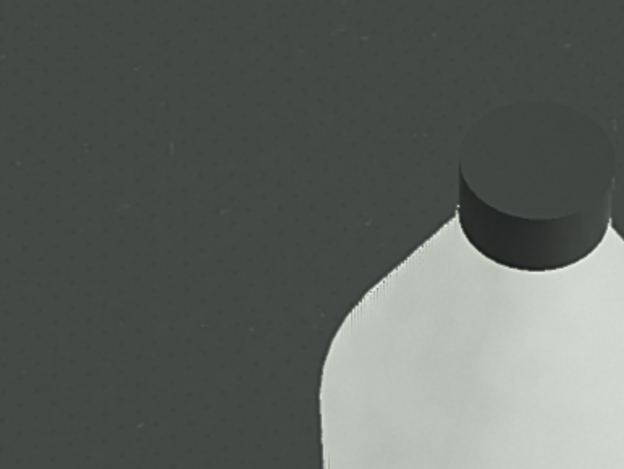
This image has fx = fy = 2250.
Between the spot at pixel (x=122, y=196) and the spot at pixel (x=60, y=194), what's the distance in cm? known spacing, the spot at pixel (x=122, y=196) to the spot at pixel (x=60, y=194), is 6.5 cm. 6.5 centimeters.
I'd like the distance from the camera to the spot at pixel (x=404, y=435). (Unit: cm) 56 centimeters.
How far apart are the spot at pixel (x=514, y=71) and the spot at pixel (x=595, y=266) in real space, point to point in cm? 198.8 centimeters.
